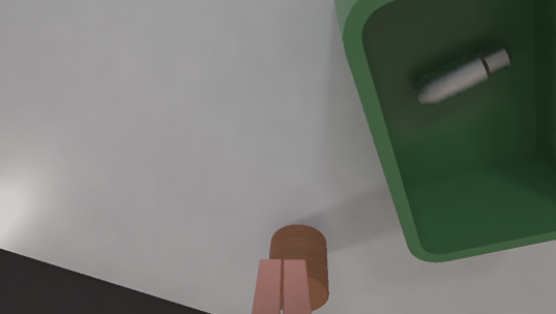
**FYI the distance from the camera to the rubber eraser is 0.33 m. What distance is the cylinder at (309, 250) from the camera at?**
About 0.269 m.

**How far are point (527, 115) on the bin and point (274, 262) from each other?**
About 0.191 m.

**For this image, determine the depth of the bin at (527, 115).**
About 0.222 m.

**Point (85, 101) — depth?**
About 0.242 m.

